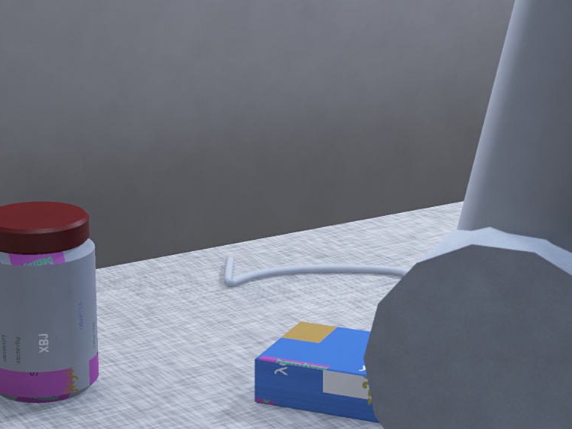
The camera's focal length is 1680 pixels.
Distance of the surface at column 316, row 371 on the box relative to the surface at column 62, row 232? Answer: 16.4 cm
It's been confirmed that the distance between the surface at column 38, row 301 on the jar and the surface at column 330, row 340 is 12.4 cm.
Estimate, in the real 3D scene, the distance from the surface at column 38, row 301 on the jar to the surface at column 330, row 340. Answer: 12.4 cm
